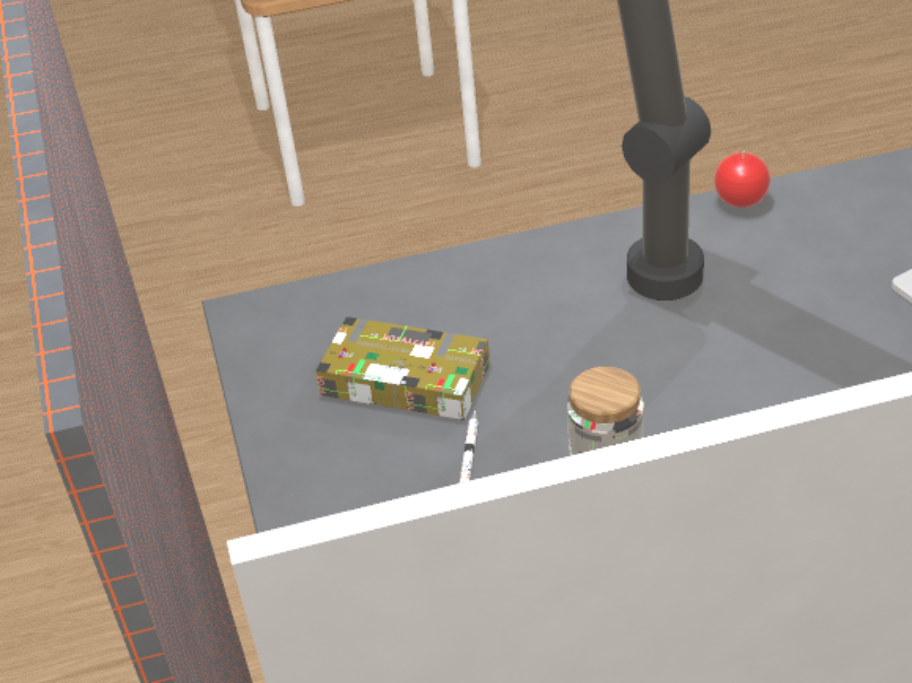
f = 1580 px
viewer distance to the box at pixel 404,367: 1.63 m
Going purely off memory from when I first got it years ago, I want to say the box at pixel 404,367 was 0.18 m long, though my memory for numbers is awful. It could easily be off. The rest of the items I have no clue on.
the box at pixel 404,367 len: 0.17 m
